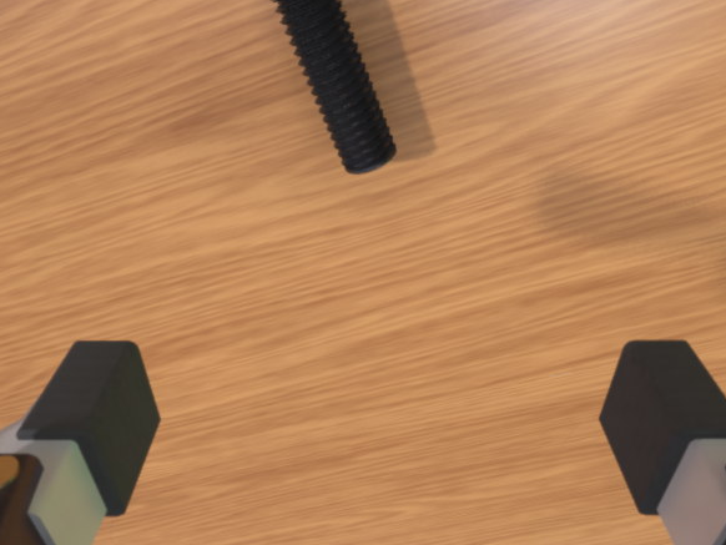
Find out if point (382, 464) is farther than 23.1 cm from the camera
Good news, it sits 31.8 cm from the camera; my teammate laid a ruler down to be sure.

Yes

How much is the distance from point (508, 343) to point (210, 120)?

Approximately 16.3 cm

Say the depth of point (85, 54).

Approximately 19.2 cm

